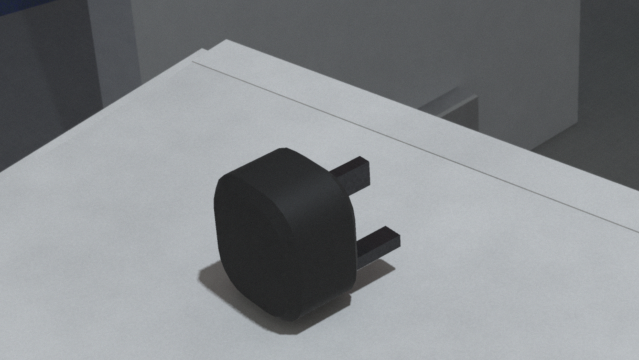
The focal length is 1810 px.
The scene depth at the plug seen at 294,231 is 47.5 cm.
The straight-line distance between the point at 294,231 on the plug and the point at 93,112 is 273.2 cm.
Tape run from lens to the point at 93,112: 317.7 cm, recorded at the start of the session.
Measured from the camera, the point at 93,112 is 317.7 cm away.
